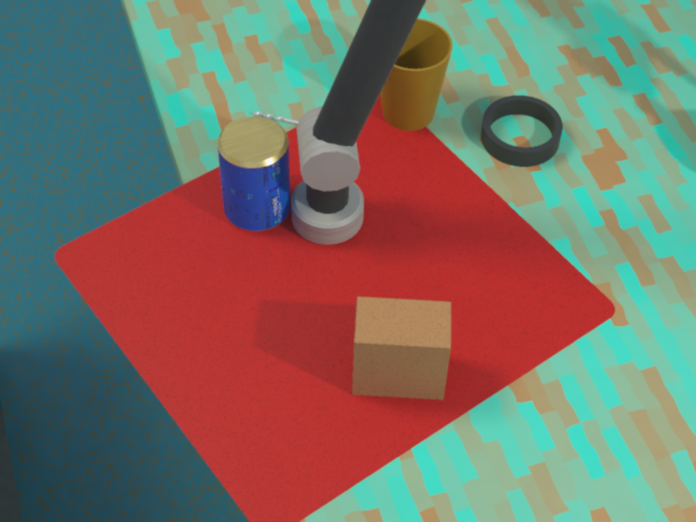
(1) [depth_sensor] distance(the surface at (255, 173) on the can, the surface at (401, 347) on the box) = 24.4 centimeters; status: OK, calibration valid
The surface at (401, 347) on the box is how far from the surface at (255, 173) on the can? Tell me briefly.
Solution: Based on your figure, 24.4 centimeters.
